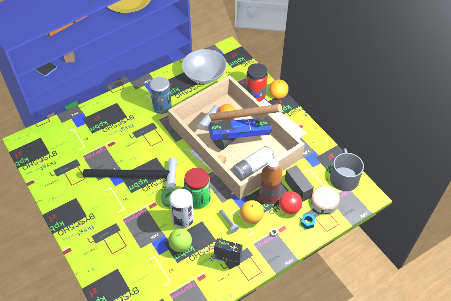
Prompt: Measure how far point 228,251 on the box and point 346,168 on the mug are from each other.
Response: Straight line: 1.7 feet.

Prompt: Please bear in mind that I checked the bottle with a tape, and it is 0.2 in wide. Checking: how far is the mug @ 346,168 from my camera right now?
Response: Estimated at 6 feet.

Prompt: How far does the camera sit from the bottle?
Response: It's about 5.5 feet away.

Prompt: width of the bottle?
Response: Roughly 0.2 feet. The 0.2 in figure must have the wrong number or unit.

